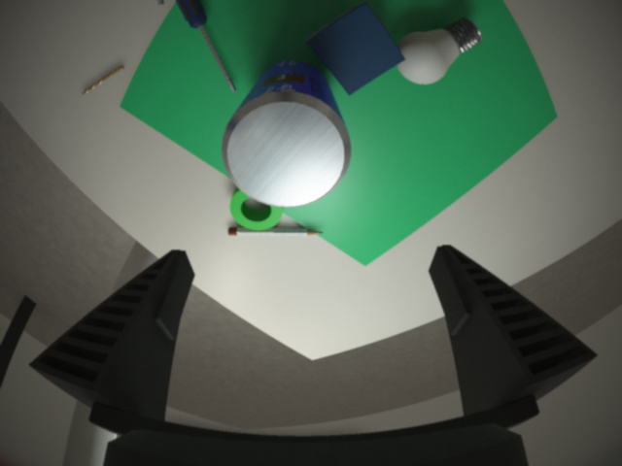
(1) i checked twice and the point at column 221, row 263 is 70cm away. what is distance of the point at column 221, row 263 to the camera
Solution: 70cm
